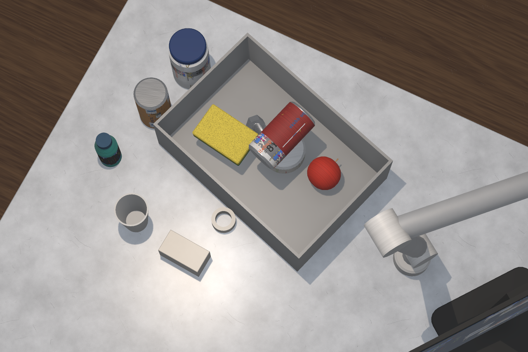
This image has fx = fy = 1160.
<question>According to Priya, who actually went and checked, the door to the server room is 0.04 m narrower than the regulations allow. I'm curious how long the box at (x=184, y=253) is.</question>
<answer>0.09 m</answer>
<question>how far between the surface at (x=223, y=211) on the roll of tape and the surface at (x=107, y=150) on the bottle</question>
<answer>0.25 m</answer>
